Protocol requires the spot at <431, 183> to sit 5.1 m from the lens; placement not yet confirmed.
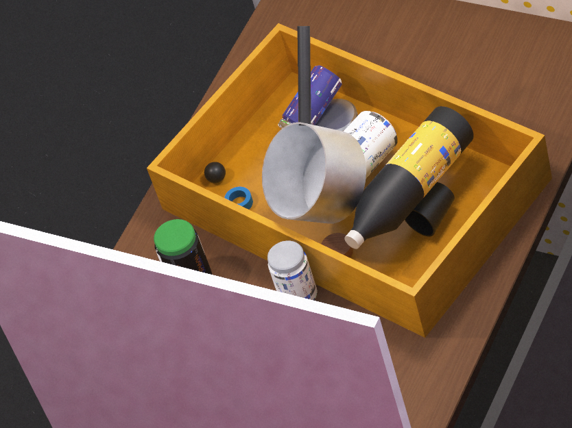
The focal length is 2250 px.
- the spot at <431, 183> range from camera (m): 3.9
